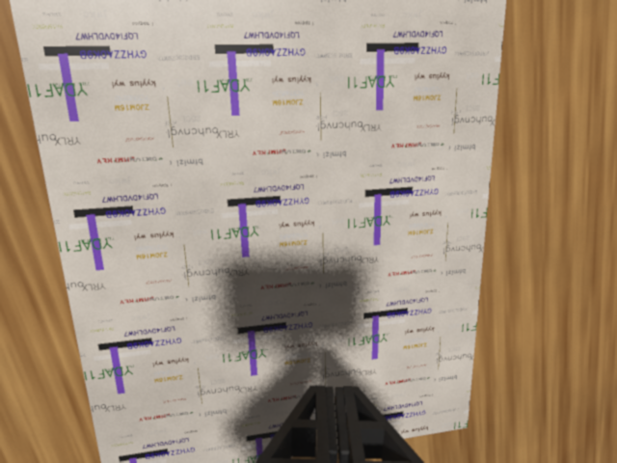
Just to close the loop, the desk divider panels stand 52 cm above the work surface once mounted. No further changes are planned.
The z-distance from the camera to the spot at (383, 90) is 21 cm.
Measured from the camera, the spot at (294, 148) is 21 cm away.
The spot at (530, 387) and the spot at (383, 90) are 20 cm apart.
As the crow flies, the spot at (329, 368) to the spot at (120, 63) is 18 cm.
